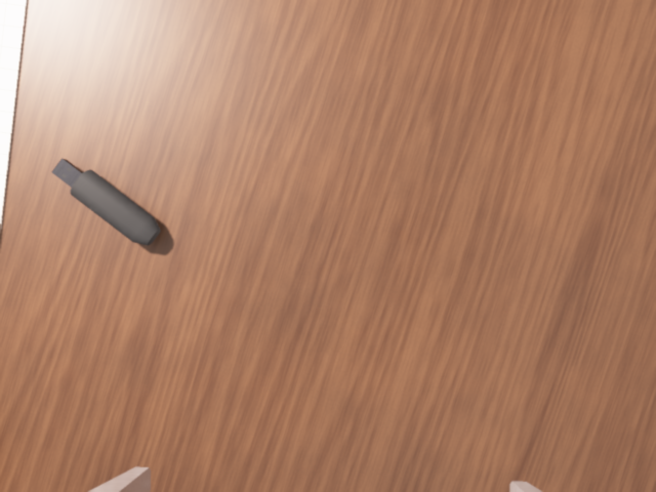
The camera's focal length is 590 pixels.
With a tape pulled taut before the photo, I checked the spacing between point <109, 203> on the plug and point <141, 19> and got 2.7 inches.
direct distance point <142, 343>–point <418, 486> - 4.6 inches.
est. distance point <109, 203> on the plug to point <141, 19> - 2.7 inches.
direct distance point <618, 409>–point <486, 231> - 3.2 inches.
